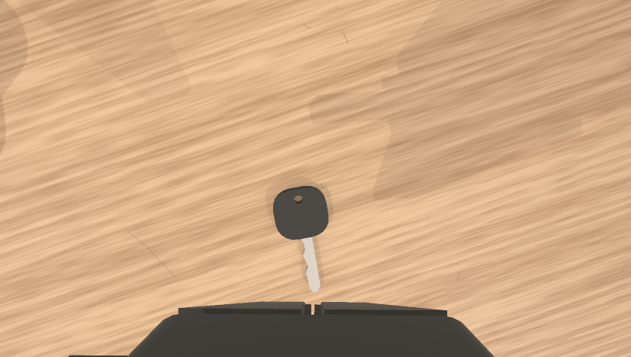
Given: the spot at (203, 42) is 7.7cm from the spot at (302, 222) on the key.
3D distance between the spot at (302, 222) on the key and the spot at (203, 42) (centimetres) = 7.7
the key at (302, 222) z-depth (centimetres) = 16.3
